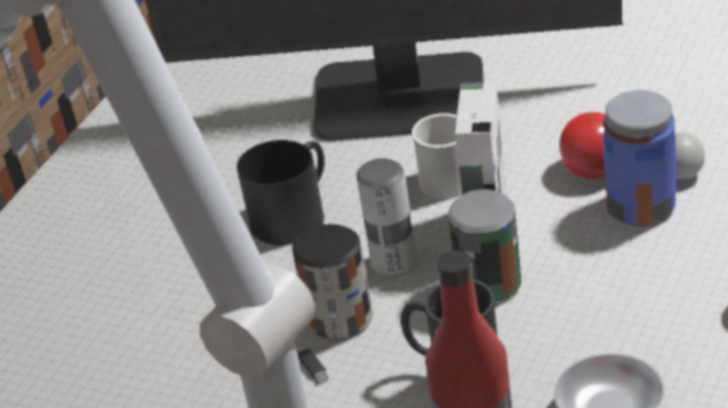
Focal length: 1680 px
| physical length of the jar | 0.16 m |
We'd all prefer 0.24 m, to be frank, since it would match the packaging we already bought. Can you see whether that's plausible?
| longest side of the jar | 0.16 m |
